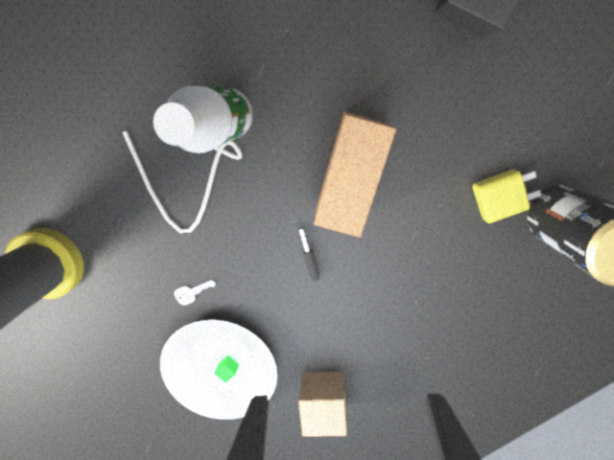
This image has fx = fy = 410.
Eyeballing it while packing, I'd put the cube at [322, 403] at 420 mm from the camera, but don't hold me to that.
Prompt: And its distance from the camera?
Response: Its depth is about 495 mm.

